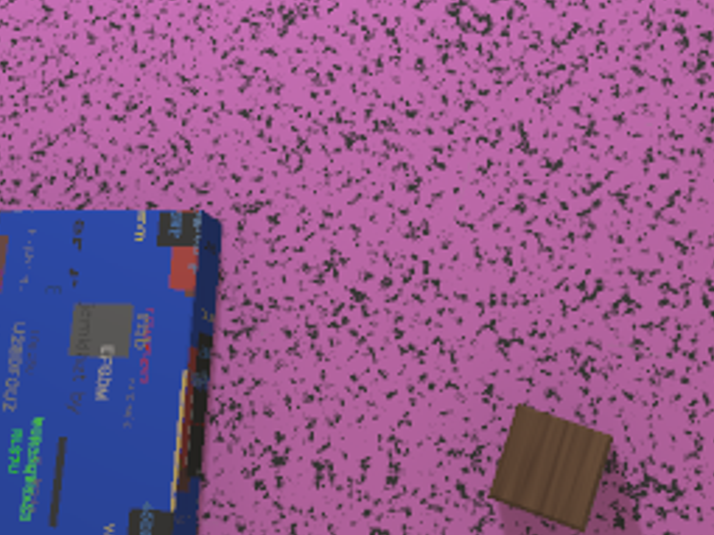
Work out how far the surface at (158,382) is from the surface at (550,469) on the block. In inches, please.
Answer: 5.3 in
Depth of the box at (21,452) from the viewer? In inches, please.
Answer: 14.9 in
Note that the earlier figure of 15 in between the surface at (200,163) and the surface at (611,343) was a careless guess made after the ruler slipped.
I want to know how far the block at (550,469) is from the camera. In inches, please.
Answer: 13.1 in
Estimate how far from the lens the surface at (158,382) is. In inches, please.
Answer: 14.7 in
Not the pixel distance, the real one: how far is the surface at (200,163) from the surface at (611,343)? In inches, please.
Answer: 6.5 in
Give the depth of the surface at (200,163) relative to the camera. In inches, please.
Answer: 16.2 in
